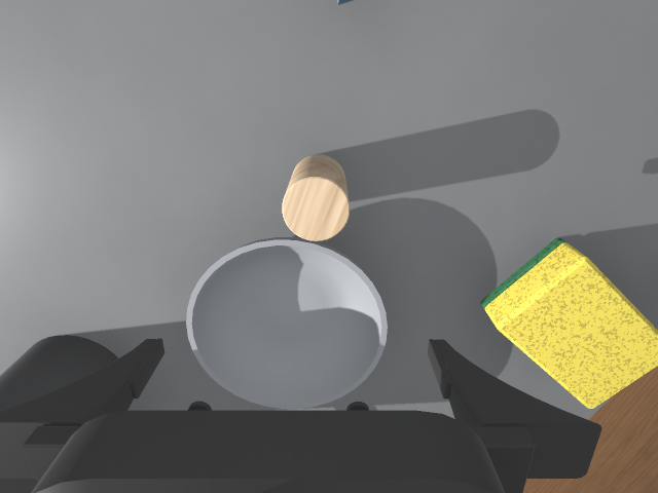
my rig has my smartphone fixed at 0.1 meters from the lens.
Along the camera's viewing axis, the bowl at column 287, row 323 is 0.247 meters out.
